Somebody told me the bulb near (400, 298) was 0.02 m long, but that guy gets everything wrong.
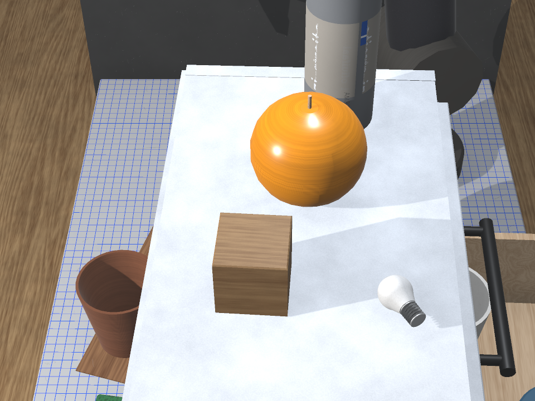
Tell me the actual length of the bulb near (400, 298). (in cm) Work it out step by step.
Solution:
Distance from the camera ~ 62.2 cm
Opposite edges: (387, 276), (412, 326)
Apparent span = sqrt((412 - 387)**2 + (326 - 276)**2) = 56 px
Focal length ~ 1000 px
Real span = distance from the camera * apparent span / focal length = 62.2 * 56 / 1000 = 3.5 cm
